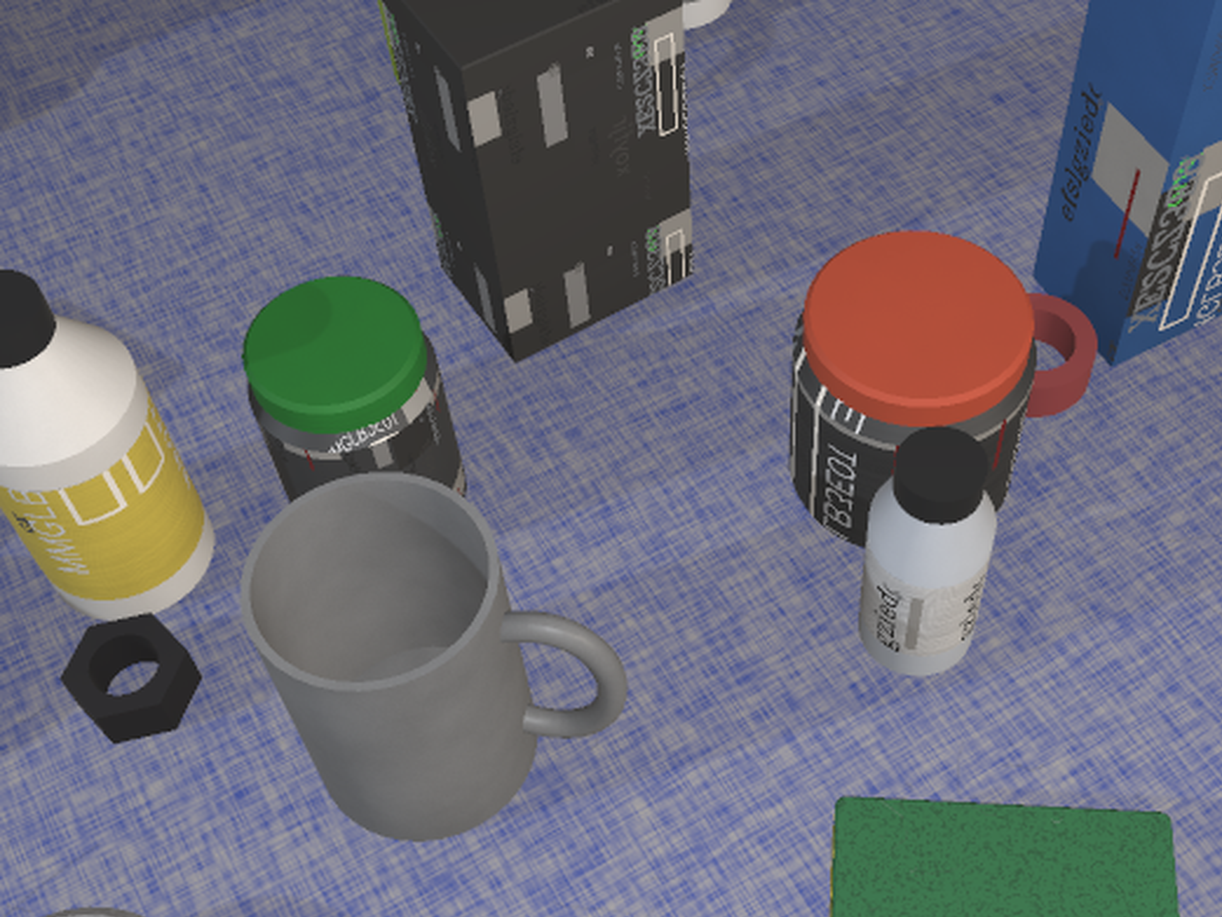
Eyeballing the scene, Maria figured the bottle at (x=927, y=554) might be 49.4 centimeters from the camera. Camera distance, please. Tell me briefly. It's 55.8 centimeters away.
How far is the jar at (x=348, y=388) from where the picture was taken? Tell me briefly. It's roughly 57 centimeters from the lens.
